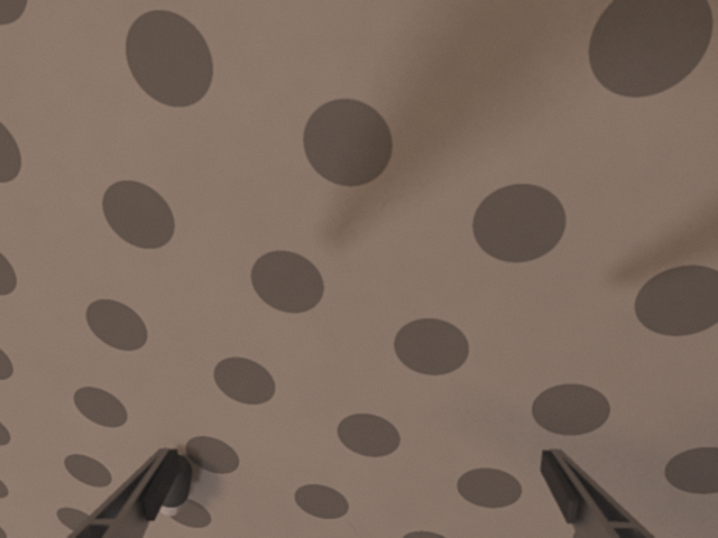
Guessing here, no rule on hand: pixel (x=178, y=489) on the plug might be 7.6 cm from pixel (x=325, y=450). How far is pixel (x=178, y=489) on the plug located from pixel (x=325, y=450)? 7.3 cm or so.
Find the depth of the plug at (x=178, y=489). Somewhere near 24.5 cm.
